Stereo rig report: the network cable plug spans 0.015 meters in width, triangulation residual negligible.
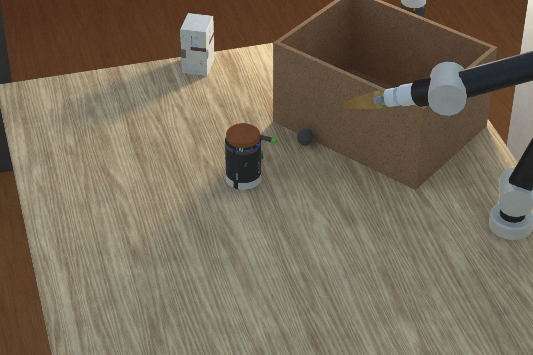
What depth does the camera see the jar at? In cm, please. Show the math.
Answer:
True span ≈ 7.6 cm
Opposite edges: (225, 156), (260, 156)
Apparent span = 260 − 225 = 35 px
Focal length ≈ 1300 px
Depth = focal length × true span / apparent span = 1300 × 7.6 / 35 = 282.3 cm
